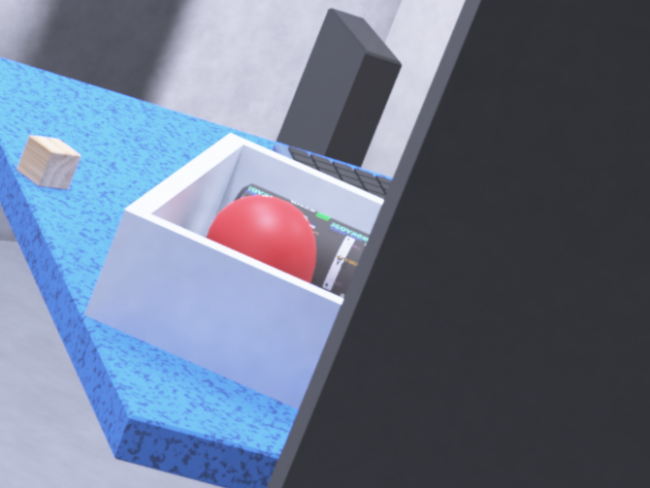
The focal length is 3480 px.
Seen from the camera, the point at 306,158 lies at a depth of 276 cm.
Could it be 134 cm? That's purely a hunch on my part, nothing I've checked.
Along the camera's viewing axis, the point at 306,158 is 276 cm out.
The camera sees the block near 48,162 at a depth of 246 cm.
